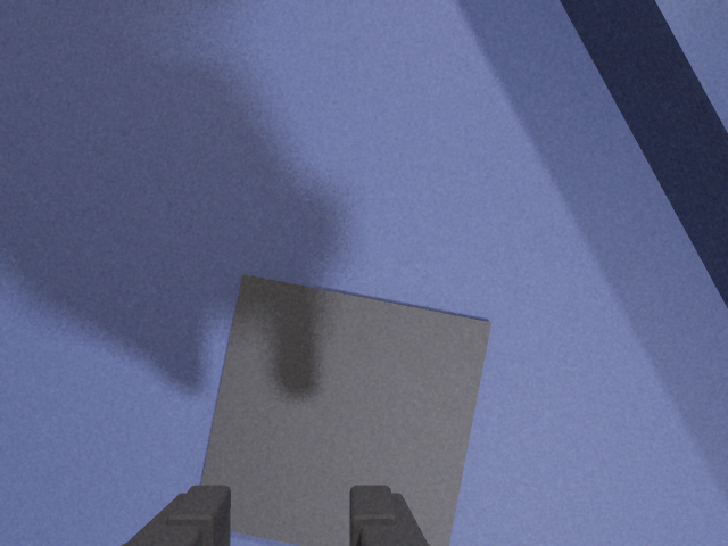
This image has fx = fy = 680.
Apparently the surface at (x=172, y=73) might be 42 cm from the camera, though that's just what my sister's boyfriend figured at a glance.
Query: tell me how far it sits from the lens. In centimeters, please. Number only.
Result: 21.1
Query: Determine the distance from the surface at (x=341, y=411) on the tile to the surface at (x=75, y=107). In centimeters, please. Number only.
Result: 12.6
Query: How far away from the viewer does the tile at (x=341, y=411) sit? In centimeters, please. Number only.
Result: 20.6
